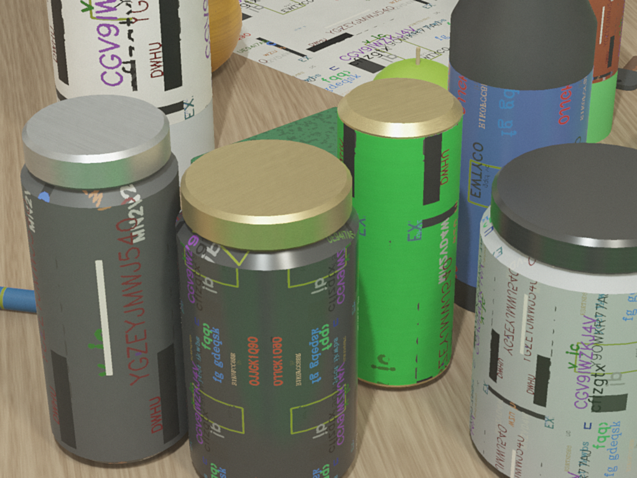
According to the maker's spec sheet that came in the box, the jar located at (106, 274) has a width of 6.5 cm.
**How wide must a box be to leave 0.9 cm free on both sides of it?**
8.3 cm

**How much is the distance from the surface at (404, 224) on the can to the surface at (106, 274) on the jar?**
14.5 cm

